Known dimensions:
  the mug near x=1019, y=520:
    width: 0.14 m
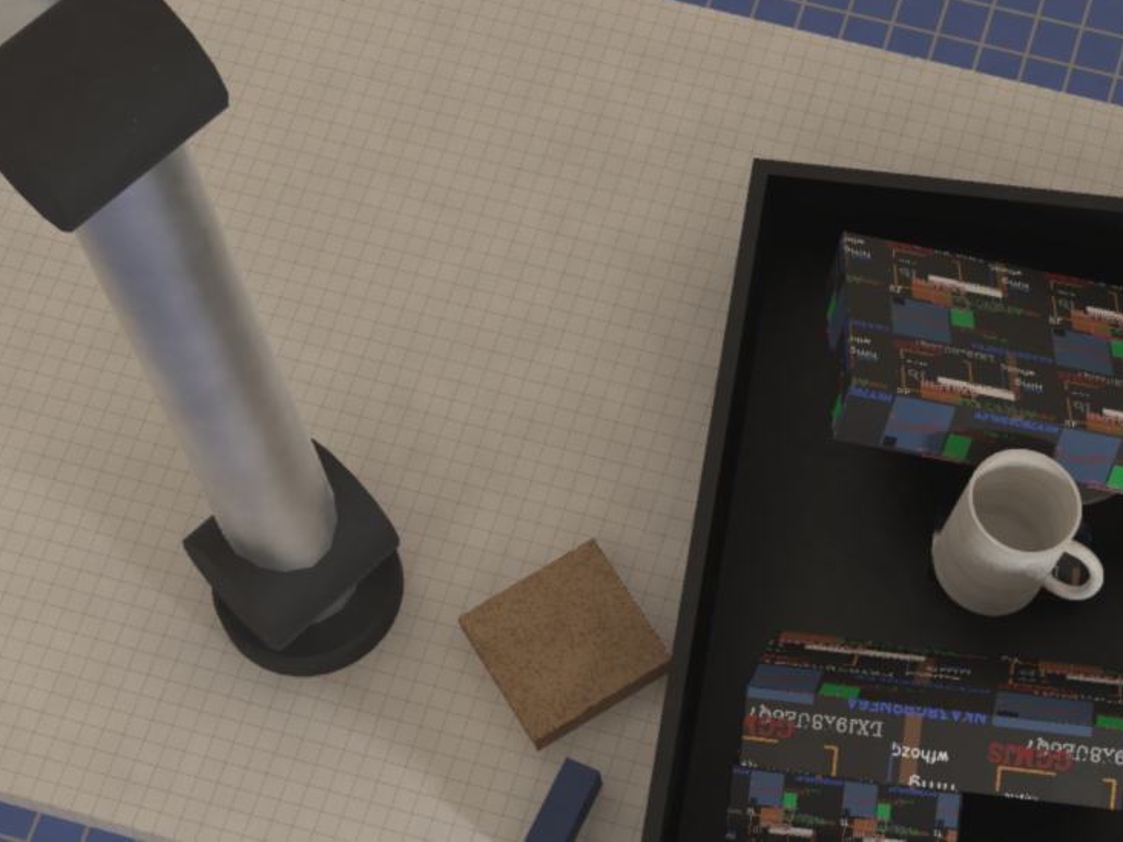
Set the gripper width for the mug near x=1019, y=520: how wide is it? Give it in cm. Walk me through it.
True size = 14.0 cm (given)
So the width is 14.0 cm.
